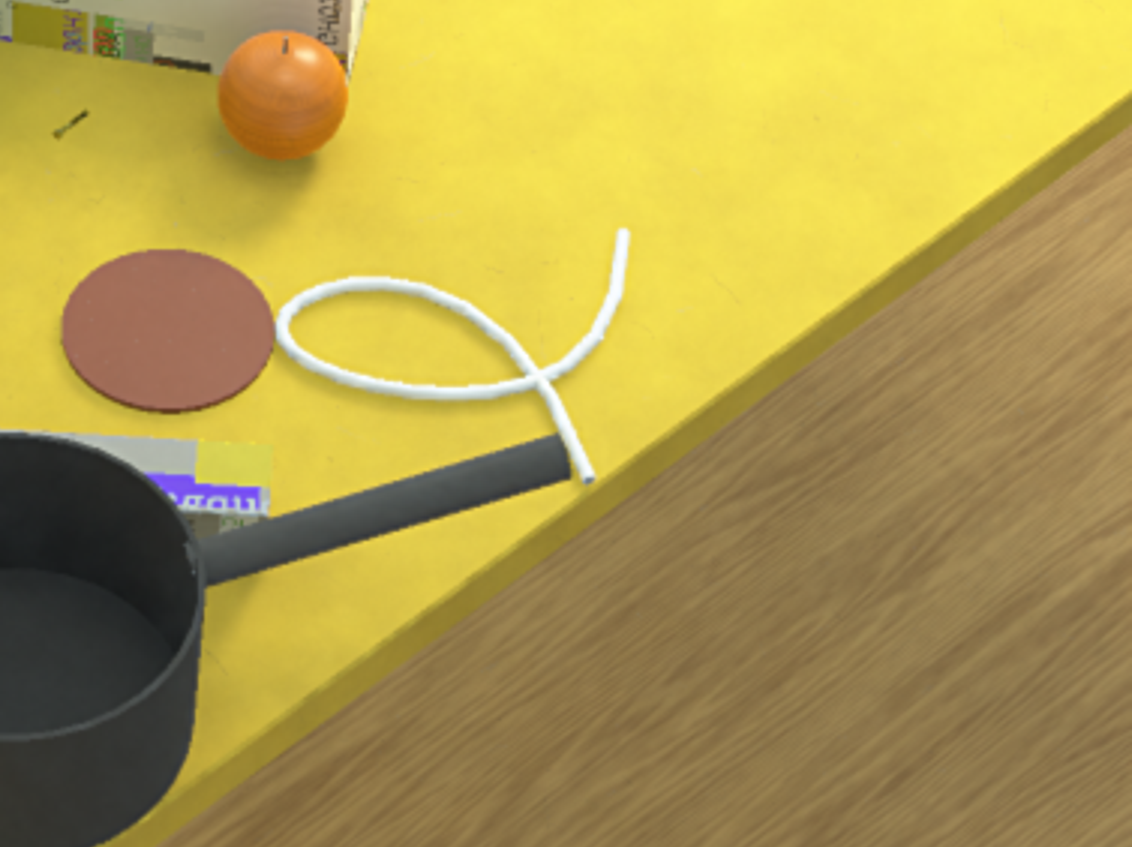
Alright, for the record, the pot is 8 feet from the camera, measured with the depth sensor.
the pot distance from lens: 8 feet
